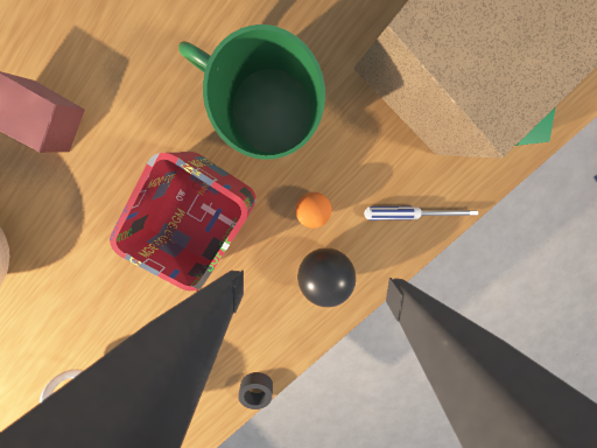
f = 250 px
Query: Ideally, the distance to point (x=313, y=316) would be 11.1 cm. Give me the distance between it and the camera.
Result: 34.5 cm
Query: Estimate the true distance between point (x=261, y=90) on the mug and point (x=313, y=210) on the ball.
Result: 13.4 cm
